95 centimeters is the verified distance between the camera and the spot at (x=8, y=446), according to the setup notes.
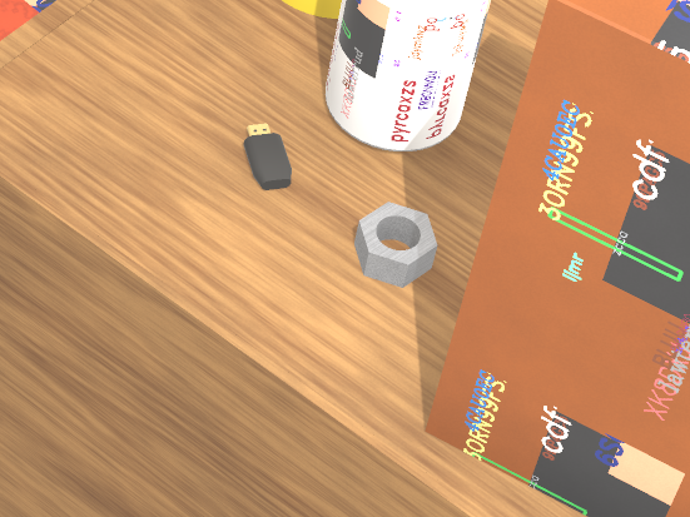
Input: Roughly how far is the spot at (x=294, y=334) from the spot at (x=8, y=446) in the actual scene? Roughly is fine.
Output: 20 centimeters
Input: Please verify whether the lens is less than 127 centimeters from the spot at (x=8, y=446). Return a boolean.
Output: true
